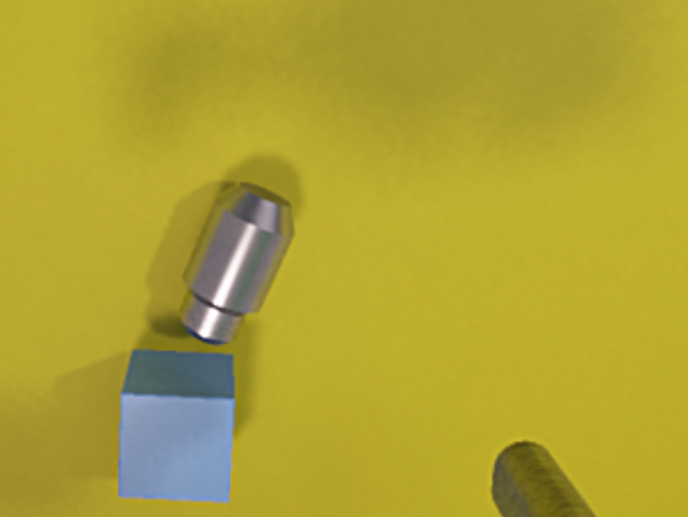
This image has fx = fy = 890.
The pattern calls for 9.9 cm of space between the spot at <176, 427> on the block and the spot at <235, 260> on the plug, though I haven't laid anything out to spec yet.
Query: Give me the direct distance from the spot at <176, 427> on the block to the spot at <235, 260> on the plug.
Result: 5 cm.
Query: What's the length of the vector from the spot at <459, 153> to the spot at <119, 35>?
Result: 10.8 cm.
